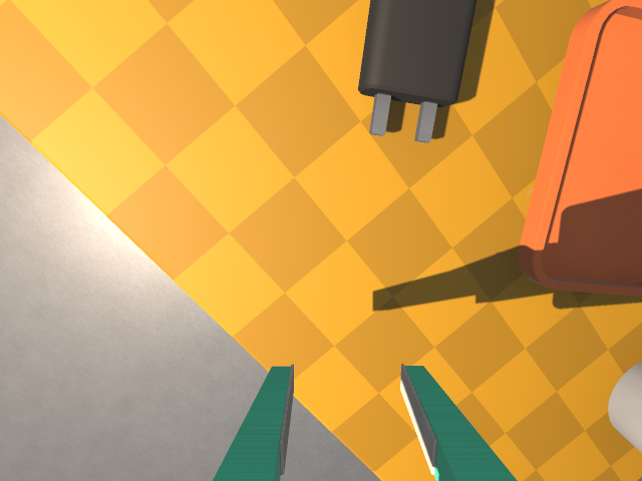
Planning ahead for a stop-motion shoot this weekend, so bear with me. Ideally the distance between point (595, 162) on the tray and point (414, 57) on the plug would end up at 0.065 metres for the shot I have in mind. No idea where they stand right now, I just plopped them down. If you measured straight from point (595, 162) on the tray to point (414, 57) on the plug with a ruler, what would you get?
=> Roughly 0.12 metres.
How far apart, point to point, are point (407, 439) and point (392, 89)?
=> Just about 0.194 metres.
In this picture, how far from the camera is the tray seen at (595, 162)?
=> Estimated at 0.192 metres.
